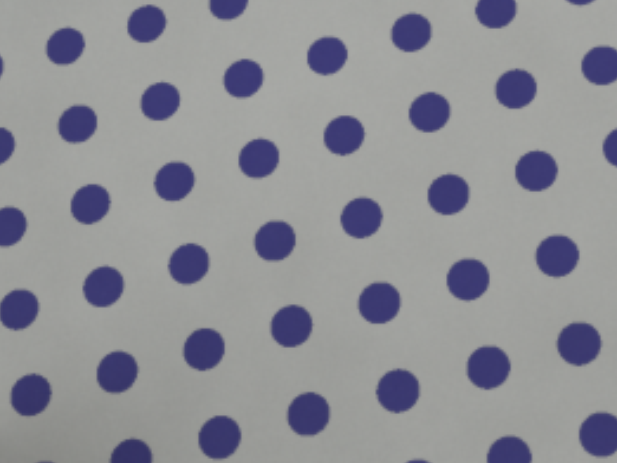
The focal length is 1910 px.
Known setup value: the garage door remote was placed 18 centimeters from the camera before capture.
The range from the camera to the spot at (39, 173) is 39.3 centimeters.
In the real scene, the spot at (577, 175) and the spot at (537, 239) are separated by 1.5 centimeters, point to point.
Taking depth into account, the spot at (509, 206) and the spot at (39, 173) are 9.7 centimeters apart.
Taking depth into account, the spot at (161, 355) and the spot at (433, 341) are 5.3 centimeters apart.
